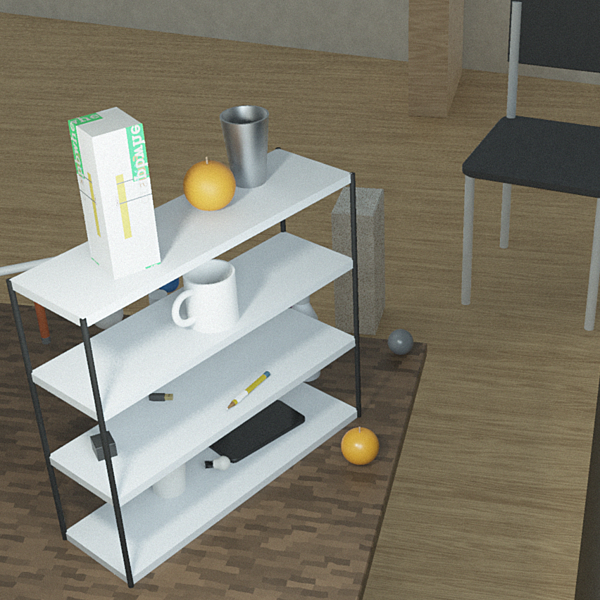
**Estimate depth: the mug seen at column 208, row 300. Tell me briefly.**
Looks like 1.55 m.

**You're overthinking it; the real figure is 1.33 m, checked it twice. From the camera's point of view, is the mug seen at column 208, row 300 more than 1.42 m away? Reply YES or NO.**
NO

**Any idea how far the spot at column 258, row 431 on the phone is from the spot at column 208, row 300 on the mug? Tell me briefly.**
Straight line: 0.31 m.

